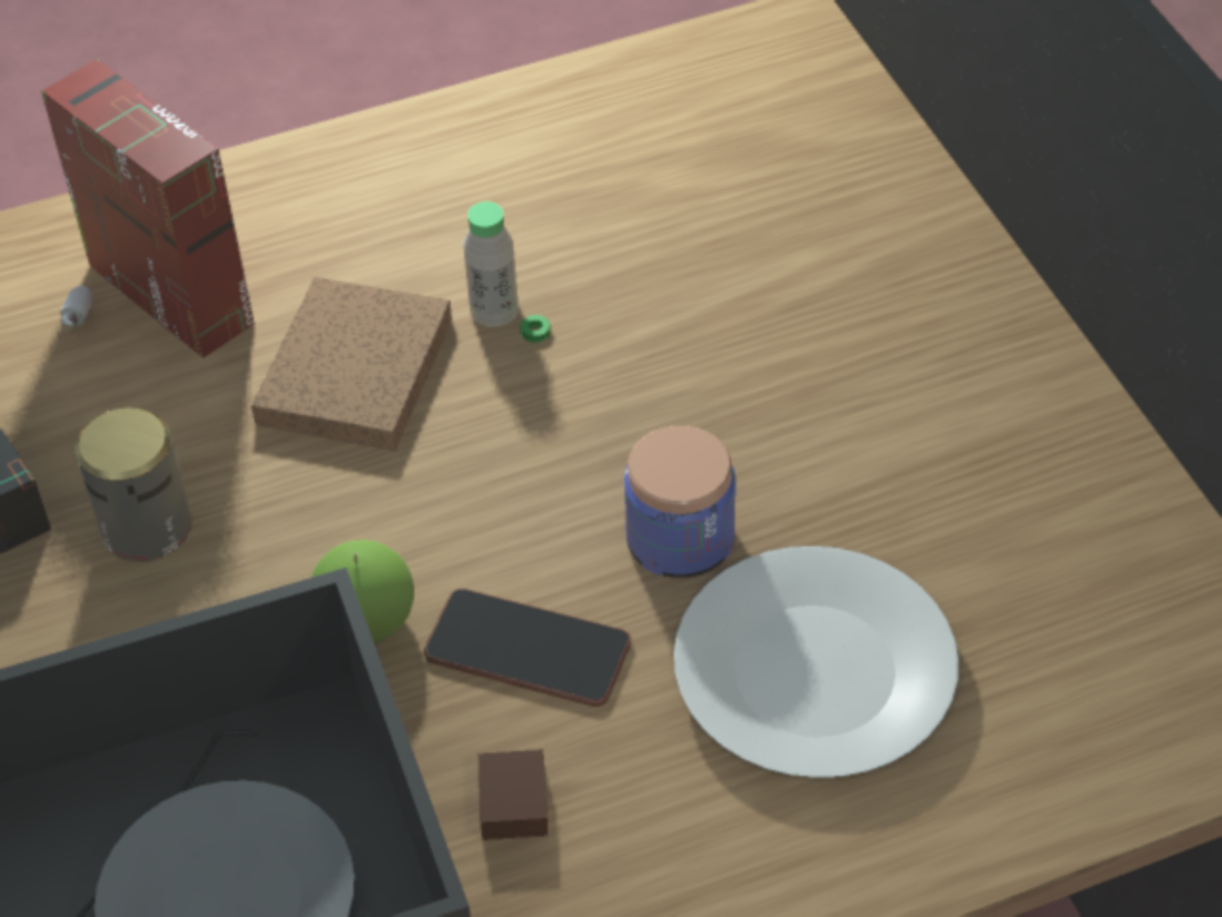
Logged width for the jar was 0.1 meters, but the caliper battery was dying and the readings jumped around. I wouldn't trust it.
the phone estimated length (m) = 0.15
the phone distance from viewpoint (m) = 1.78
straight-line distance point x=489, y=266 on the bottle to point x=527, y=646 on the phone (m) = 0.36
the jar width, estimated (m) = 0.08
